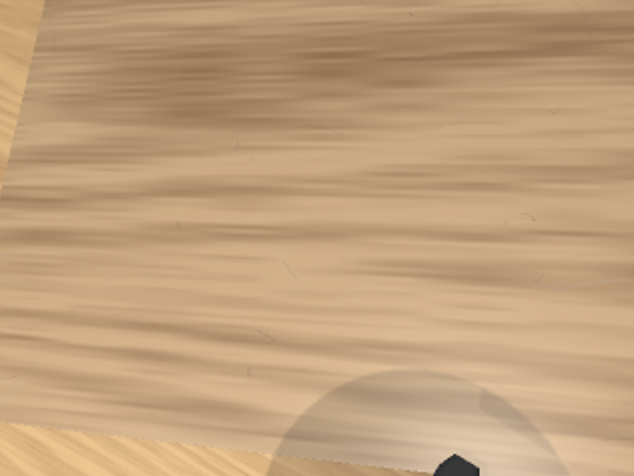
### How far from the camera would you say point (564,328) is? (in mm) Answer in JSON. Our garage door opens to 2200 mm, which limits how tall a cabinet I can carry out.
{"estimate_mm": 312}

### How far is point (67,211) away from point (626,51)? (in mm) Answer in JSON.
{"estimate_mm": 239}

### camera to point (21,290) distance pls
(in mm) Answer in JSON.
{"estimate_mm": 356}

